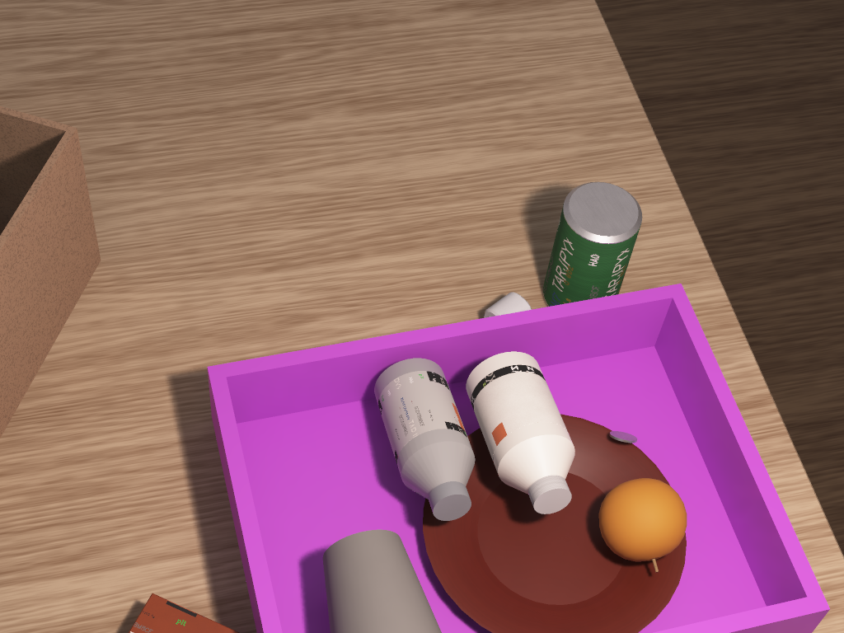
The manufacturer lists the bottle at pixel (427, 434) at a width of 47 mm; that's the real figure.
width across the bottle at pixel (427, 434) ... 47 mm
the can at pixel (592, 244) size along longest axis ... 86 mm
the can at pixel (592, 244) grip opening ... 54 mm
